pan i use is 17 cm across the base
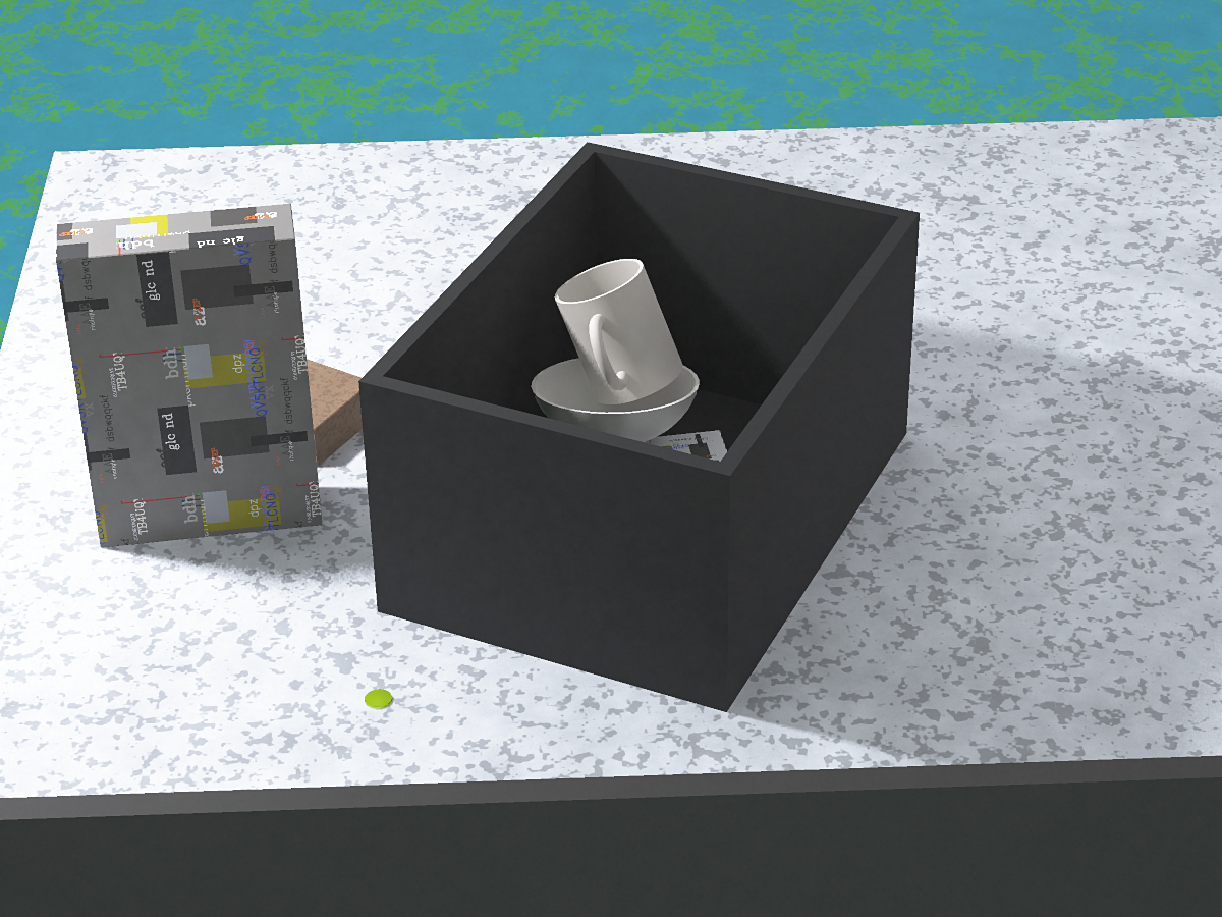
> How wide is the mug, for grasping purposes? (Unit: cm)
About 7 cm.
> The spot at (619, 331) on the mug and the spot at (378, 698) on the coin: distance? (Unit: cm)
The distance is about 35 cm.
